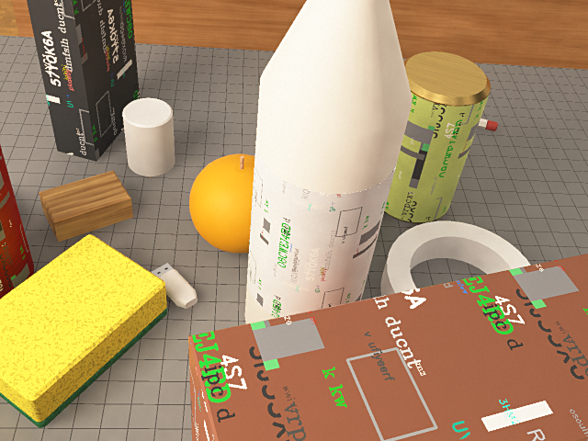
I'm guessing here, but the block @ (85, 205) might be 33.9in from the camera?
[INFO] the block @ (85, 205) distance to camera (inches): 19.1
